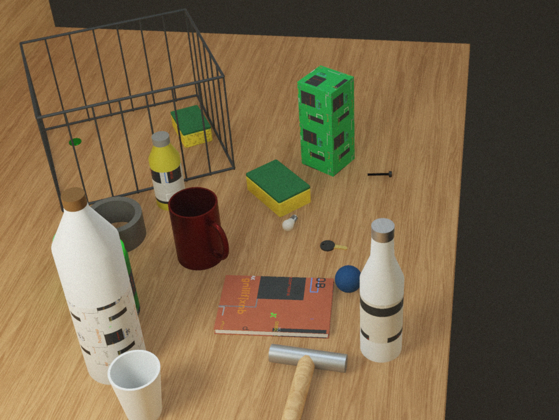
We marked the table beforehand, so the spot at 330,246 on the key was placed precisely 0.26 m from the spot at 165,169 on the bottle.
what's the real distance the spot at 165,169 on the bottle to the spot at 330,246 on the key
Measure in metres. 0.26
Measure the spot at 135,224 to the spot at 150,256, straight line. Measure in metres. 0.049
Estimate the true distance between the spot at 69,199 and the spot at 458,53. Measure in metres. 0.922
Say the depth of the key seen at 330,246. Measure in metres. 1.203
